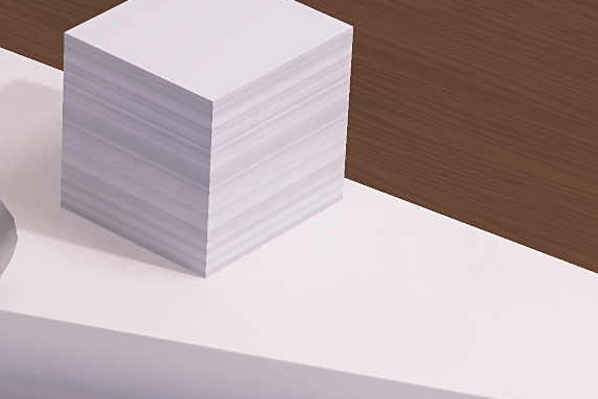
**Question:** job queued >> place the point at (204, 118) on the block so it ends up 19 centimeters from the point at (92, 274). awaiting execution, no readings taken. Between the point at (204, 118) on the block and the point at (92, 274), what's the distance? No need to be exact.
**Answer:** 5 centimeters

